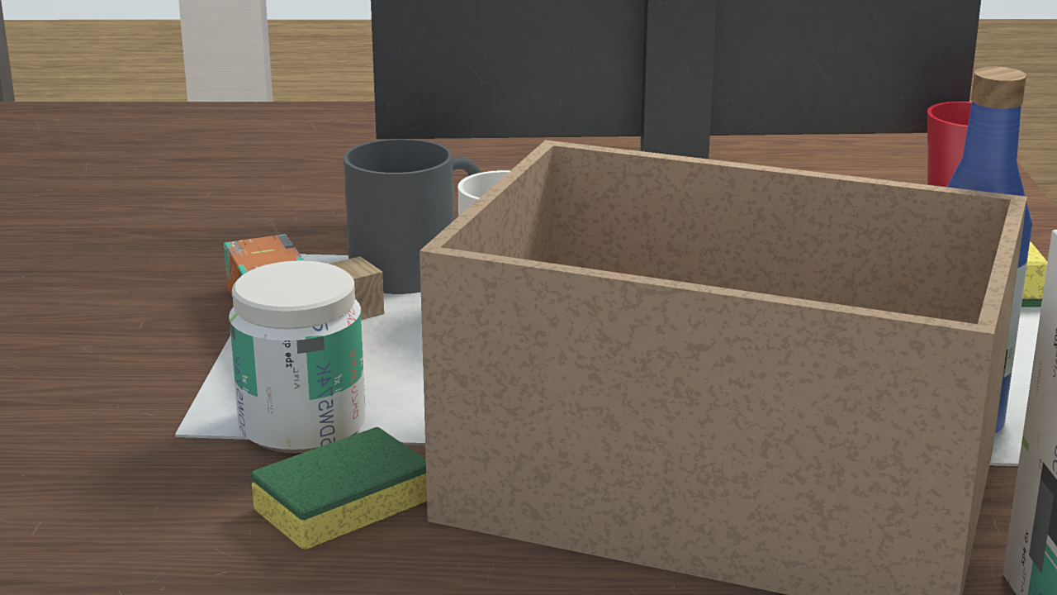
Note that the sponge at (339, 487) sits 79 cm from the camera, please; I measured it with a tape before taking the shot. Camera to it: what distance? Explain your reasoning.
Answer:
Distance = 79.0 cm (as stated)
There's nothing to calculate: the depth is 79.0 cm.
